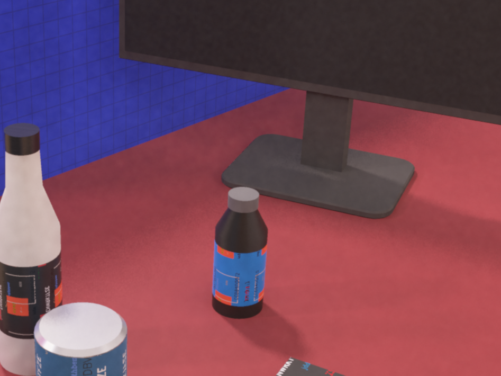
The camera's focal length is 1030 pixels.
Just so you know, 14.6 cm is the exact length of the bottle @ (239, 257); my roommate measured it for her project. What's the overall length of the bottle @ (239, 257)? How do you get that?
Real size ≈ 14.6 cm (from the question)
Answer: 14.6 cm
